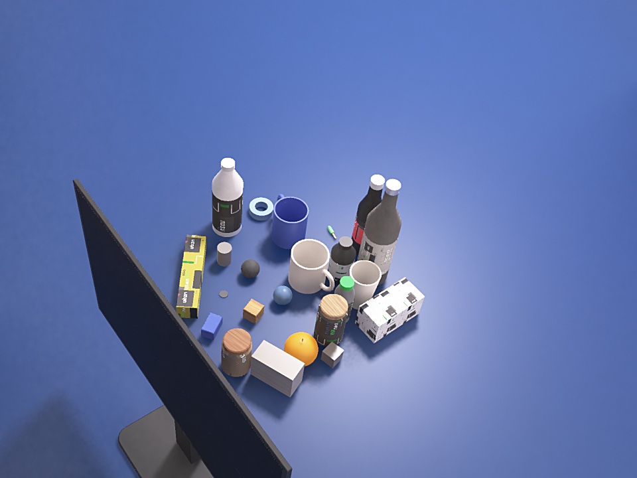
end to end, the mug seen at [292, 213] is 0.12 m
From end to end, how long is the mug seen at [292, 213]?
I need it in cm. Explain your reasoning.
Physical size: about 12.0 cm (from the question)
There's nothing to calculate: the length is 12.0 cm.
